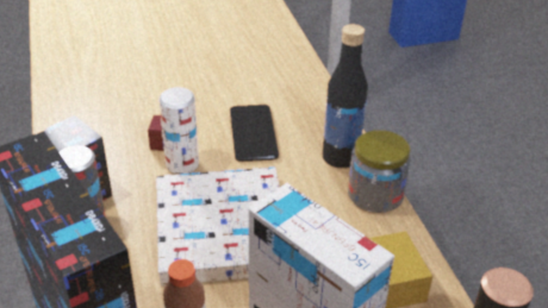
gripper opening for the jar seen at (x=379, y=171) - 80mm
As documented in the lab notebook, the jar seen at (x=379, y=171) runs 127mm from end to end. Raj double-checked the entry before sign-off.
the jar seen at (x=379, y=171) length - 127mm
